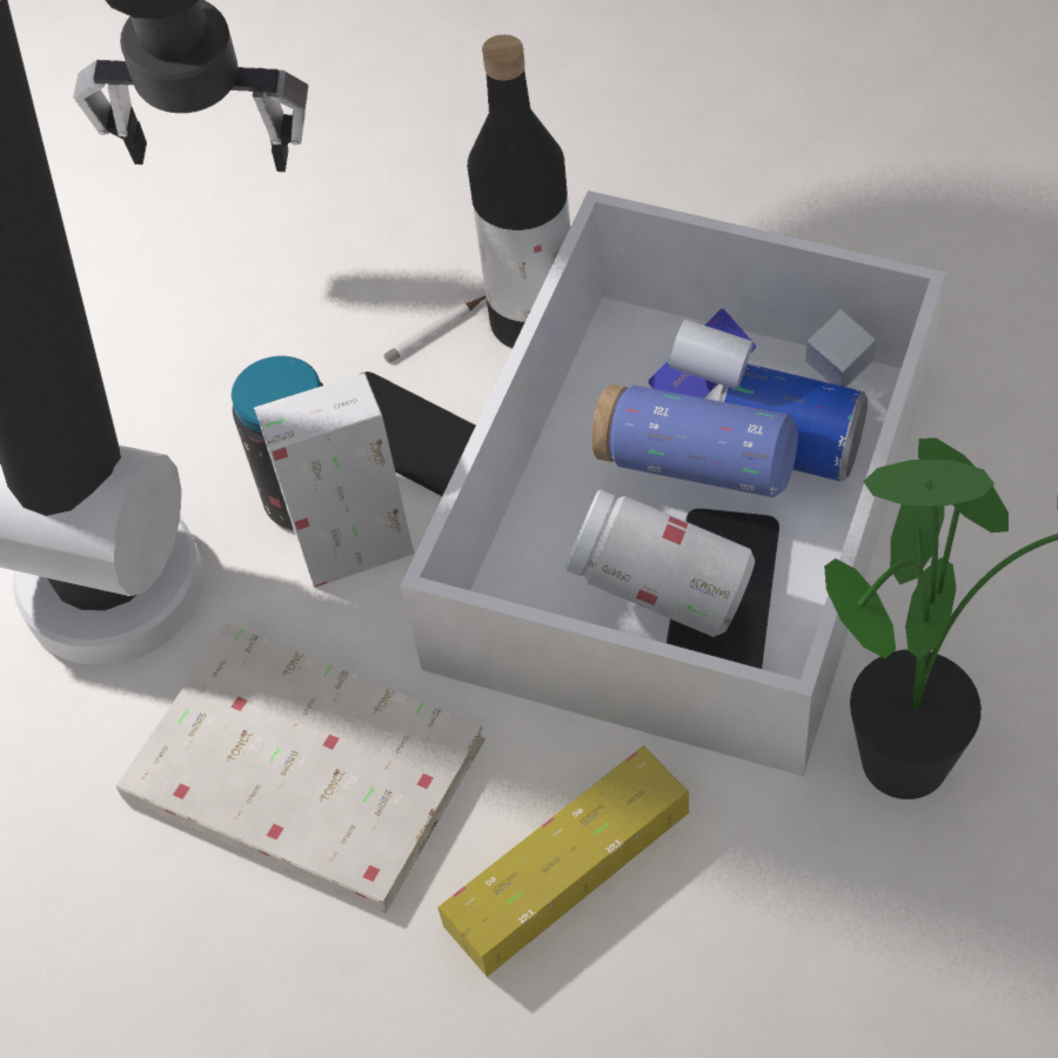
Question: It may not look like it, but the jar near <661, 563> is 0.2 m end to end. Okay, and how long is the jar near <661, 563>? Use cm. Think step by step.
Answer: Actual span ≈ 20.0 cm (your figure)
So the length is 20.0 cm.
